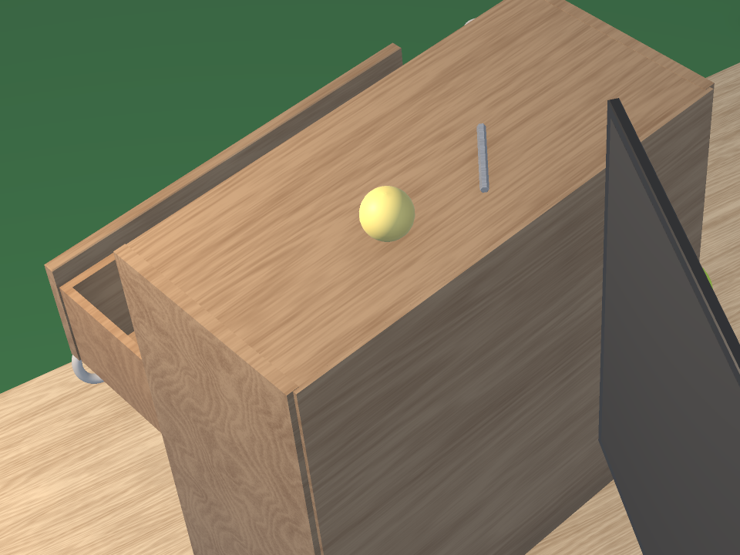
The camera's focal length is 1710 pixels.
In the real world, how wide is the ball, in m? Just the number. 0.039
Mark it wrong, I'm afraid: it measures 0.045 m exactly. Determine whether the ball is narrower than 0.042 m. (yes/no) No.
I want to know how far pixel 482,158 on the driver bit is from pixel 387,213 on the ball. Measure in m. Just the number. 0.13
